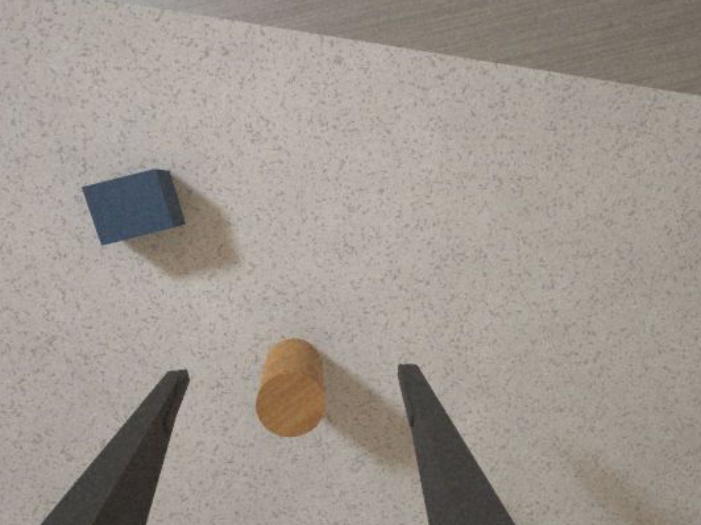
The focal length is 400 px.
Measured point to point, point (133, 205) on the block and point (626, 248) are 228 mm apart.
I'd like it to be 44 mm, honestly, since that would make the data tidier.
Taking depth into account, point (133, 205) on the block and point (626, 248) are 228 mm apart.
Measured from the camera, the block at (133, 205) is 155 mm away.
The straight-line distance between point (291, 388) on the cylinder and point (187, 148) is 112 mm.
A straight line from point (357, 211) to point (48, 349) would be 158 mm long.
